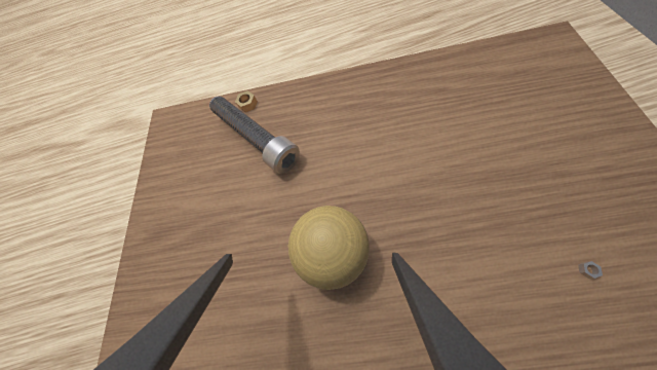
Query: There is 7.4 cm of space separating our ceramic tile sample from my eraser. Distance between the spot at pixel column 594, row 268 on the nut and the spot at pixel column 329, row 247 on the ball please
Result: approx. 18.4 cm
